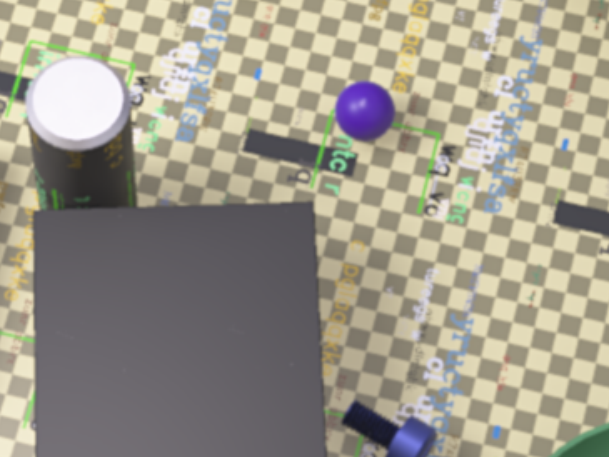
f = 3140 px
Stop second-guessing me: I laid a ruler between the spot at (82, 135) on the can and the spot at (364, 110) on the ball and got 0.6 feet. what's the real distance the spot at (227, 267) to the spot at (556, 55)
~0.8 feet.

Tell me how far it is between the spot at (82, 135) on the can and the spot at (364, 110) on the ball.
0.6 feet.

